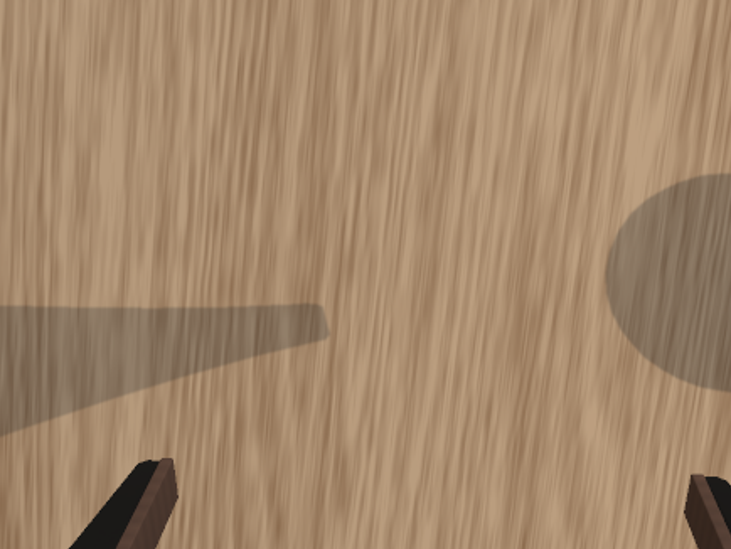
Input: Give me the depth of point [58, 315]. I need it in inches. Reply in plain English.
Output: I'd say 6.5 inches.
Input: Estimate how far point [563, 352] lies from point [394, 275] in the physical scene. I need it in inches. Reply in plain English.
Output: It comes to 1.5 inches.
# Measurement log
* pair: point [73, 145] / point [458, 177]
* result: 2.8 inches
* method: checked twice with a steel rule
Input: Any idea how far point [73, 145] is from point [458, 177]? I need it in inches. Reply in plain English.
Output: 2.8 inches
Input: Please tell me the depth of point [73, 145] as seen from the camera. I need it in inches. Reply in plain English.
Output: The camera is 6.2 inches from point [73, 145].
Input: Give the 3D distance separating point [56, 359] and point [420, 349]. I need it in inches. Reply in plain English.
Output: Straight line: 2.7 inches.
